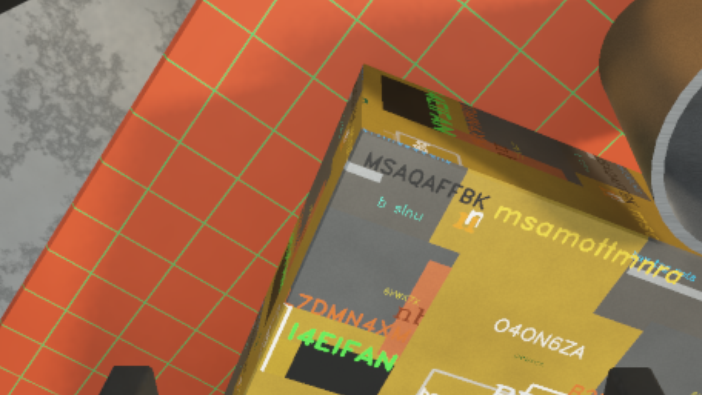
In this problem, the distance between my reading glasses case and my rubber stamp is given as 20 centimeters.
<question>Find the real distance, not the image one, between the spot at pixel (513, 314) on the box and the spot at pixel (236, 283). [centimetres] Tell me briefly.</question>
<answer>It's about 12.4 centimeters.</answer>
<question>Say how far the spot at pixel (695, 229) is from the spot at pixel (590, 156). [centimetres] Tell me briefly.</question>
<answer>It's about 7 centimeters.</answer>
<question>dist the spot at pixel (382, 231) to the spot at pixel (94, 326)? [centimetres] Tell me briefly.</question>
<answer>I'd say 16.7 centimeters.</answer>
